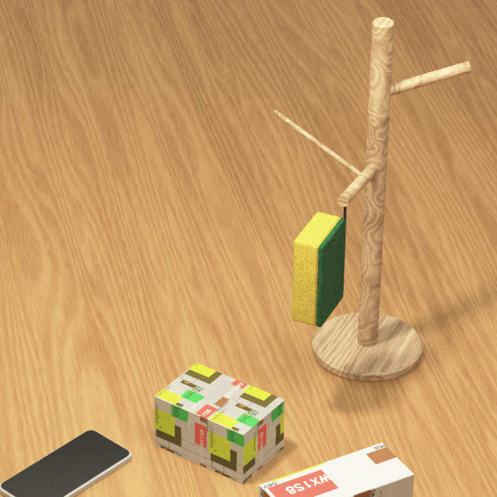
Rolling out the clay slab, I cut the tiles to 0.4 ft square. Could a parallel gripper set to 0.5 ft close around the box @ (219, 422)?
Yes
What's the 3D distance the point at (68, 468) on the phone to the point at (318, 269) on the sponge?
About 1.2 ft
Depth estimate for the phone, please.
About 7.7 ft
